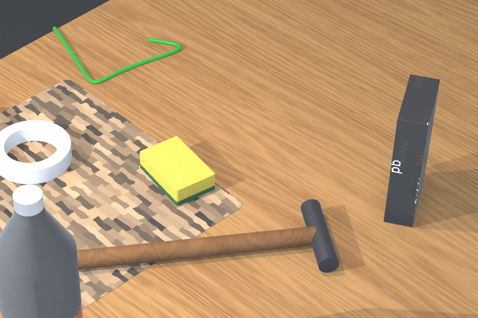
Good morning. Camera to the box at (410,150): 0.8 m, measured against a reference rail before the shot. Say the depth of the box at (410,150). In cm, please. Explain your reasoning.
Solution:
Depth = 80.0 cm, as given
There's nothing to calculate: the depth is 80.0 cm.
